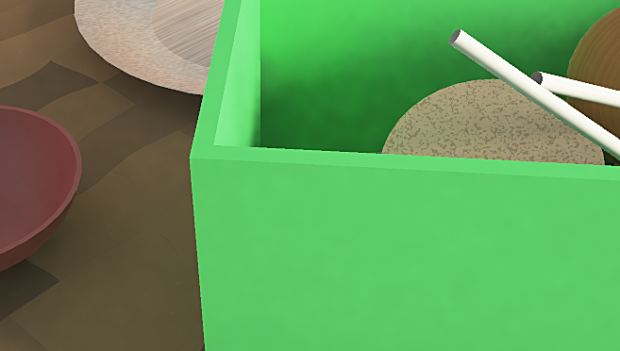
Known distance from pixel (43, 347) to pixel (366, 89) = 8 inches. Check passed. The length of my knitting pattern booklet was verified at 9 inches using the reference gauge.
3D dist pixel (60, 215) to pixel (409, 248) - 7 inches
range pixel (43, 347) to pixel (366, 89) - 8 inches
